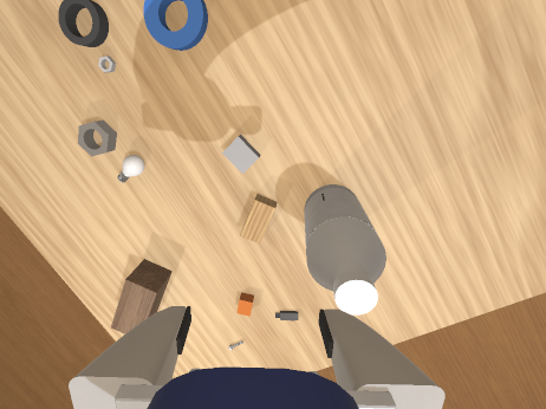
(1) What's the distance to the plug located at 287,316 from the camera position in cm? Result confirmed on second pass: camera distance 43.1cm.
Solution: 43.1 centimetres
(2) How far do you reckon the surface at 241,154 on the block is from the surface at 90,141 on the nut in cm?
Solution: 18.5 centimetres
